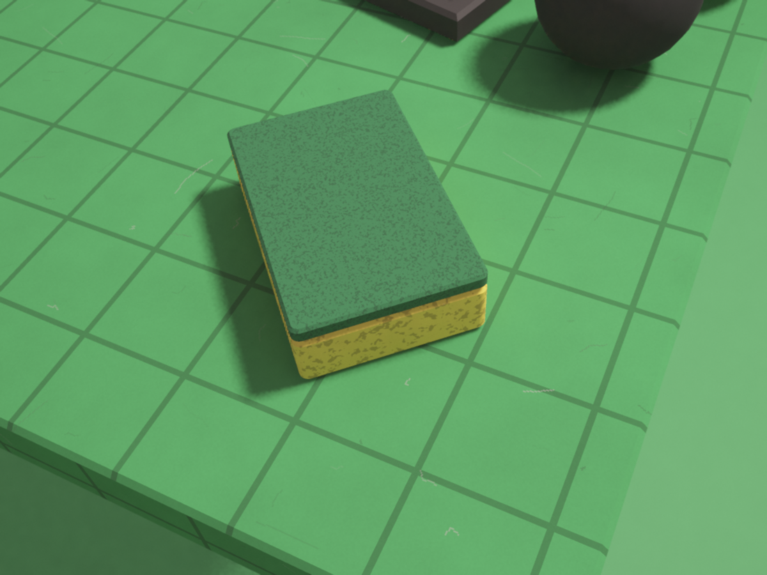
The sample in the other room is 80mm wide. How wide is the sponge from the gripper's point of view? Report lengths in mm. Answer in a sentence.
The width of the sponge is 63mm.
